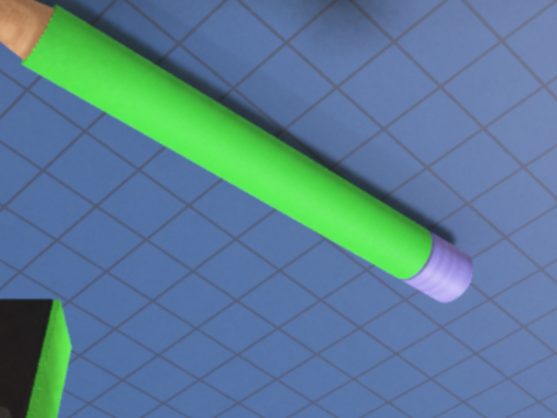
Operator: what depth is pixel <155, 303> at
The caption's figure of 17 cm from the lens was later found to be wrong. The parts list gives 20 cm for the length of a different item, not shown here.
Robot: 22 cm
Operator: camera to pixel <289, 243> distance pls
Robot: 21 cm
